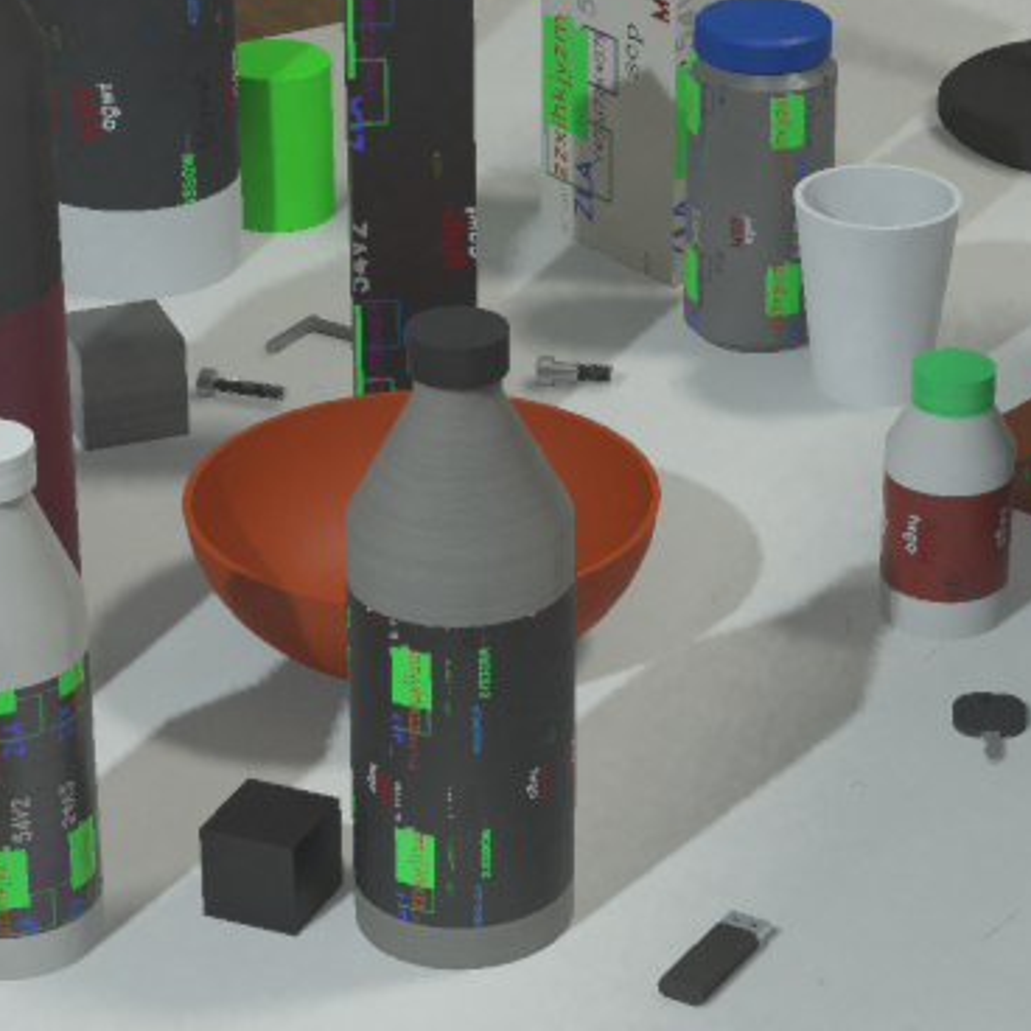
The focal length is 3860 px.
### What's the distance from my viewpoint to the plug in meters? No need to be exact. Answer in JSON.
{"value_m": 1.17}

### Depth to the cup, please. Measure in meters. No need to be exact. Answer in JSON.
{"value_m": 1.51}

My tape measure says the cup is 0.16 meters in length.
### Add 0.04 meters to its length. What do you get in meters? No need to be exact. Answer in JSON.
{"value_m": 0.2}

